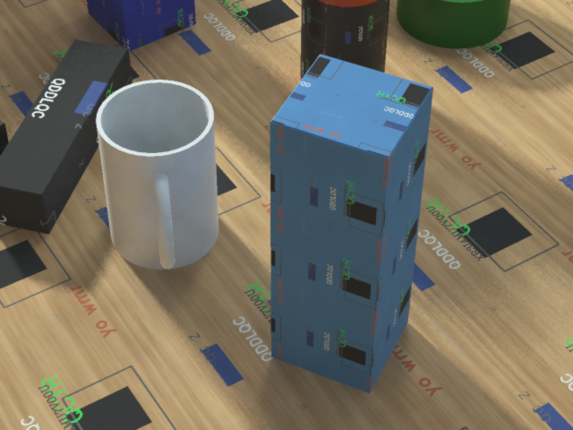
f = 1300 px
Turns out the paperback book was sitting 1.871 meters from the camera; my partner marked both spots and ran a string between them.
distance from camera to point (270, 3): 1.158 meters
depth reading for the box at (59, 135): 0.969 meters
